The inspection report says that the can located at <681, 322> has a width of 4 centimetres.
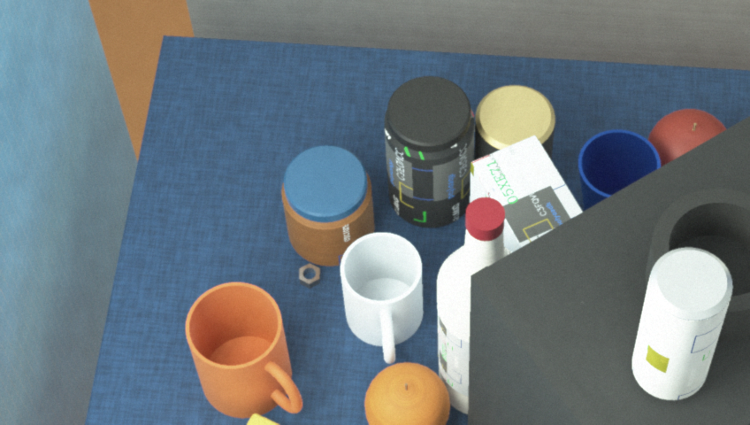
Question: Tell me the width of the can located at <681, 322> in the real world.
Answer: 4 centimetres

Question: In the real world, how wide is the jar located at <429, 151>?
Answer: 6.2 centimetres wide.

